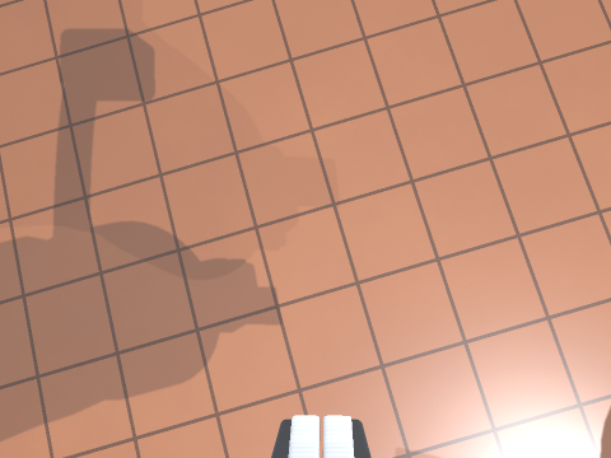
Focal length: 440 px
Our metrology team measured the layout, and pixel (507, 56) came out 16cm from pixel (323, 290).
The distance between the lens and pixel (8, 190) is 25cm.
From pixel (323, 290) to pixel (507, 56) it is 16cm.
